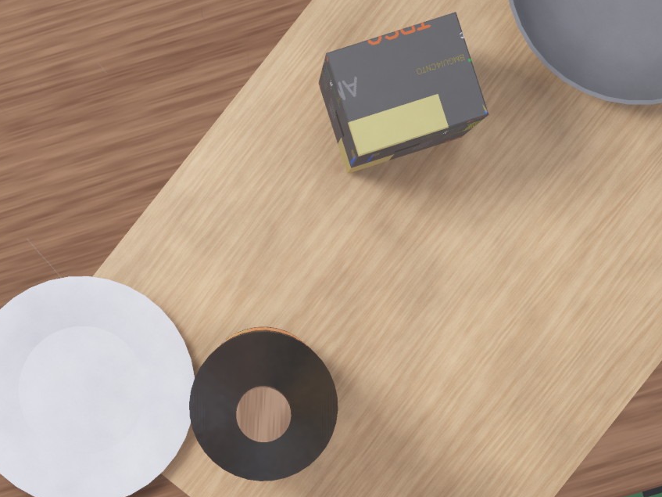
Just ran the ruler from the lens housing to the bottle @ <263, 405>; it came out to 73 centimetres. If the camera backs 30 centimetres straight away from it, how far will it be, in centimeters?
103
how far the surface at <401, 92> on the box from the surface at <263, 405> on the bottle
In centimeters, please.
18.8
